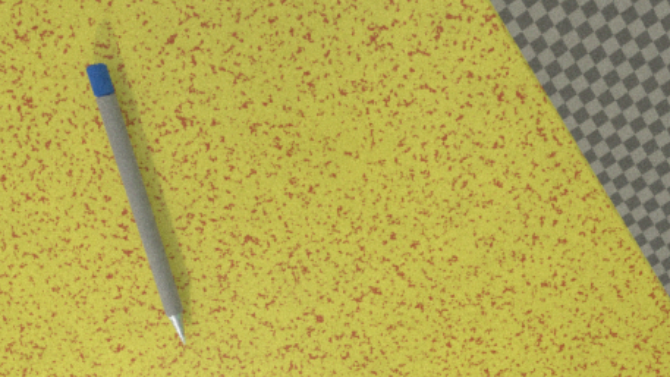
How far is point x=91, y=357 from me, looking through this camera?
23 centimetres
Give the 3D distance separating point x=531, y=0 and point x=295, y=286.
102 centimetres
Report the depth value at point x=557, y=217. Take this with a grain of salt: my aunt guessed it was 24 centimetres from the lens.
22 centimetres
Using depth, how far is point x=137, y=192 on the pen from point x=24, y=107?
6 centimetres
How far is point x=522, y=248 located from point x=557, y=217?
2 centimetres
